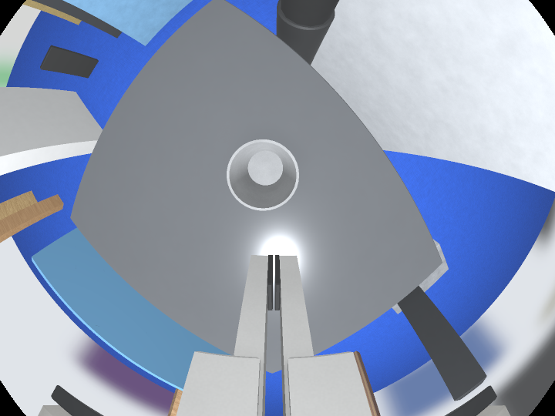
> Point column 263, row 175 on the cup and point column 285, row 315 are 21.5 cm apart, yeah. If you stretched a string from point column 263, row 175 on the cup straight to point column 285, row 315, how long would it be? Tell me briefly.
Based on your figure, 21.5 cm.
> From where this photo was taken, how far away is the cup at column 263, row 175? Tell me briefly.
25.6 cm from the camera.
